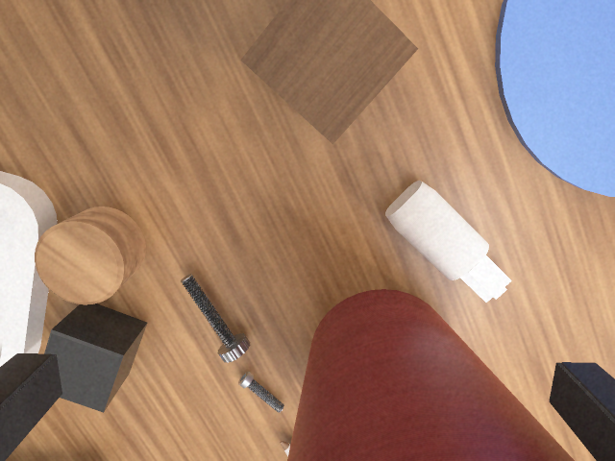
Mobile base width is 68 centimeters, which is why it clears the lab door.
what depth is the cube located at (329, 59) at roughly 11 centimeters
